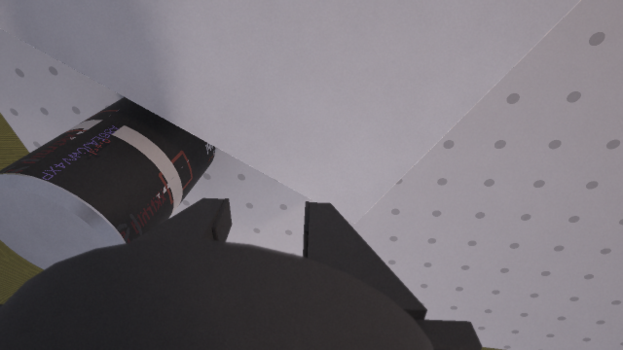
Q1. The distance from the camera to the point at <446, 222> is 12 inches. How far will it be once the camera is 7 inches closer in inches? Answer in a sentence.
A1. That would be 5 inches.

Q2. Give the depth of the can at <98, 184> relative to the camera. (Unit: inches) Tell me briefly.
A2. 7.1 inches from the camera.

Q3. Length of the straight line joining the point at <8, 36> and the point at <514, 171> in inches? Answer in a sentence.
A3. It comes to 17.6 inches.

